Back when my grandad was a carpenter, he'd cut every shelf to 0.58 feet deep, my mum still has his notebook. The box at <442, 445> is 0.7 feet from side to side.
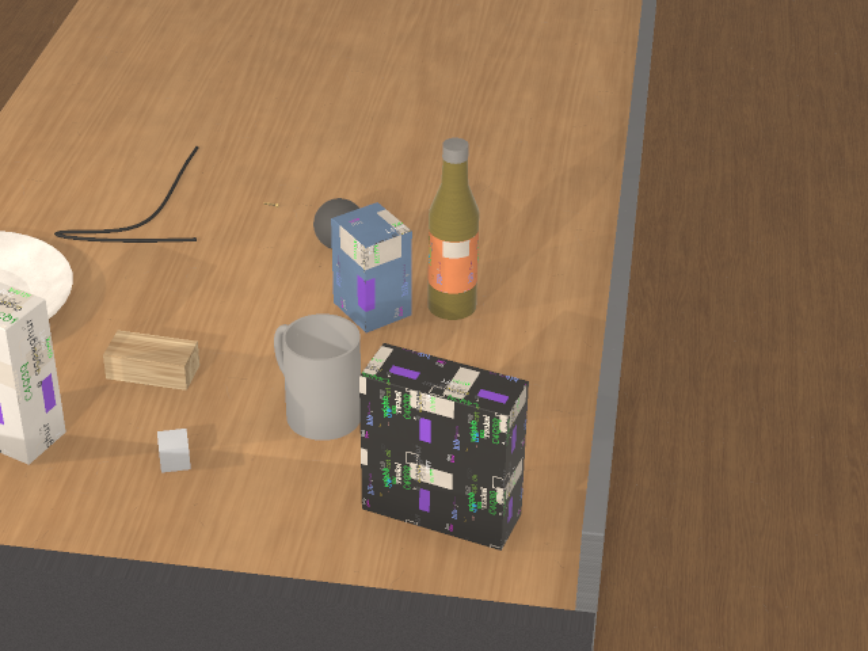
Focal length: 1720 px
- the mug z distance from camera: 7.7 feet
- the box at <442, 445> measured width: 0.7 feet
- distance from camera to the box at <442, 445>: 7.1 feet
